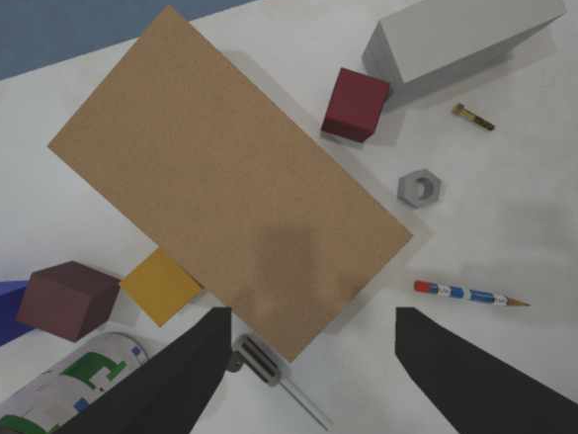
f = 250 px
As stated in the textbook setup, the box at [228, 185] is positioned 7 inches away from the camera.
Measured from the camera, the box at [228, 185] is 7 inches away.
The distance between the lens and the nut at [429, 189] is 9 inches.
